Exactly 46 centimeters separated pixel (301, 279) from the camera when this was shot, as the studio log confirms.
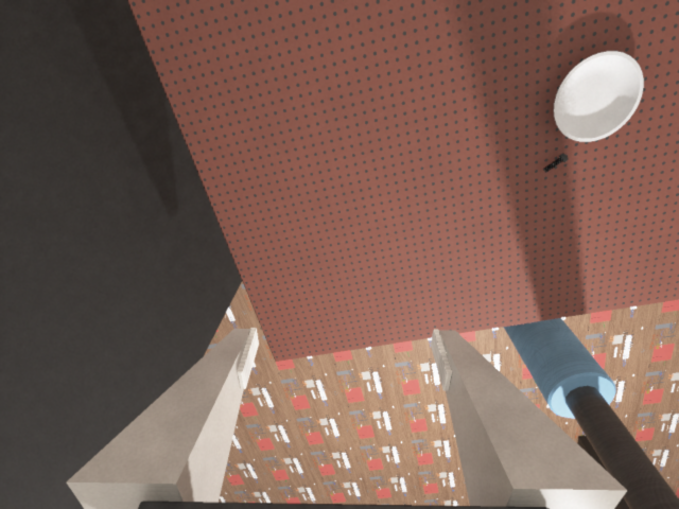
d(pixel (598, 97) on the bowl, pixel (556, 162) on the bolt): 6.7 centimeters
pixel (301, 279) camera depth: 46 centimeters
